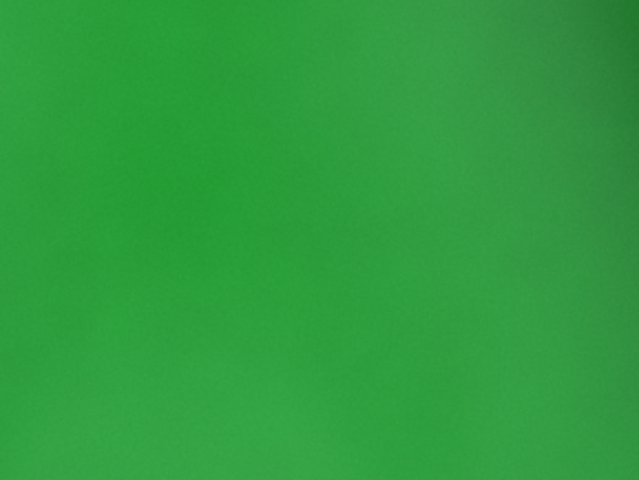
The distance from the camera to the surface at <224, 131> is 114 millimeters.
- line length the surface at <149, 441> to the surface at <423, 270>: 31 millimeters.
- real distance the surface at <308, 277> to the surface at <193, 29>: 25 millimeters.
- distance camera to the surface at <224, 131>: 114 millimeters.
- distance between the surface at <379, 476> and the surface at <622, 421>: 24 millimeters.
